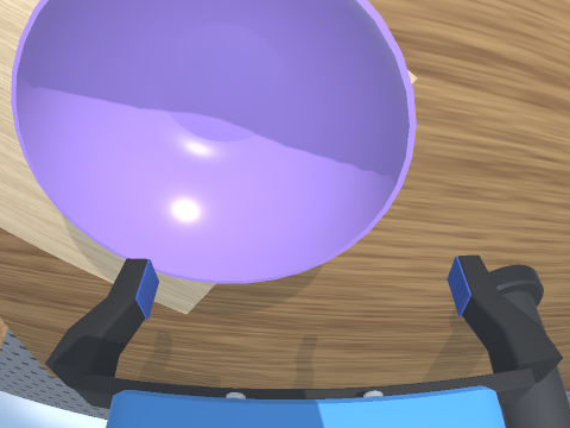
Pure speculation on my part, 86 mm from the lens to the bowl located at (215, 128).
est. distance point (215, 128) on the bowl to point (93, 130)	76 mm
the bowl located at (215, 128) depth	238 mm
